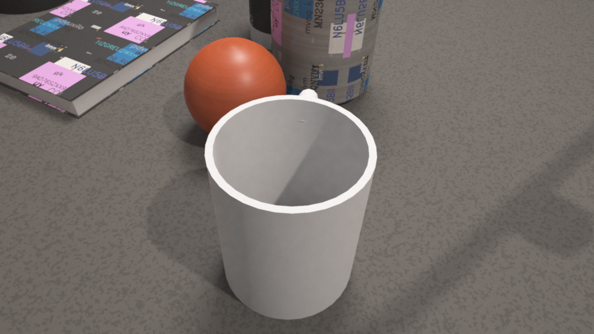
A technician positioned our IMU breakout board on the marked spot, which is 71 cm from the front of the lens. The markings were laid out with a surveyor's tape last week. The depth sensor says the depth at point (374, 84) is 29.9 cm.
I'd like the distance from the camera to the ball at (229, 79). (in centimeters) 21.2 cm from the camera.
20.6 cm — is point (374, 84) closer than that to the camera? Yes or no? No.
